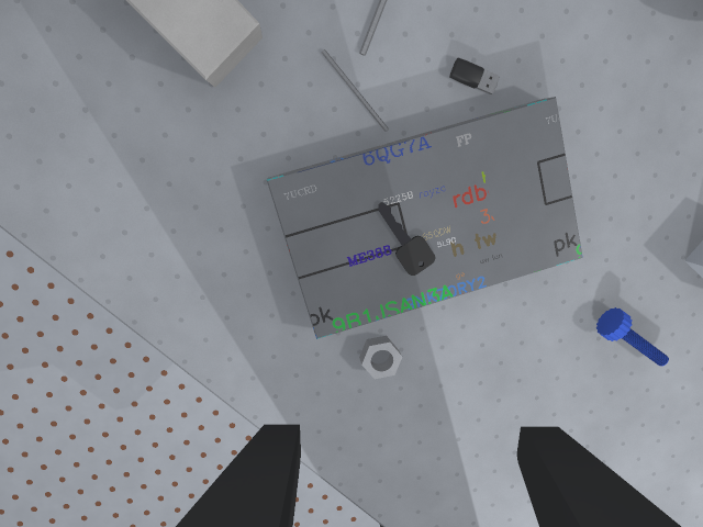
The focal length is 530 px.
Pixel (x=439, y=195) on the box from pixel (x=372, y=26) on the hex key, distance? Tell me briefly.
They're about 11.5 cm apart.
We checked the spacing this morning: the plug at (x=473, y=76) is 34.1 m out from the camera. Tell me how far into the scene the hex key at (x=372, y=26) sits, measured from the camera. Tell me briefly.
The camera is 33.2 cm from the hex key at (x=372, y=26).
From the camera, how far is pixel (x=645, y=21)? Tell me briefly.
Its depth is about 35.5 cm.
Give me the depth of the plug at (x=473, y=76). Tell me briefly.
Roughly 34.1 cm. The 34.1 m figure must have the wrong number or unit.
